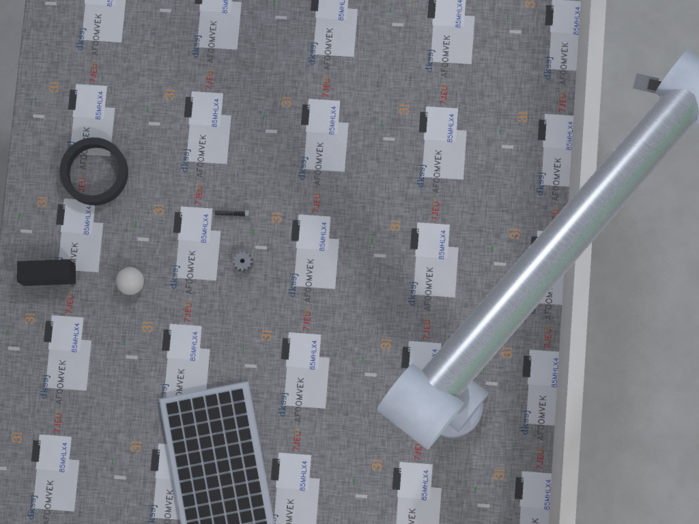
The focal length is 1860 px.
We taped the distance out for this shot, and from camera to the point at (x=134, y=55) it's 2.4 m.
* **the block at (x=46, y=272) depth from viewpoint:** 2.3 m
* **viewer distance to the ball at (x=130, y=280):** 2.3 m
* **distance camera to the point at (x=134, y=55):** 2.4 m
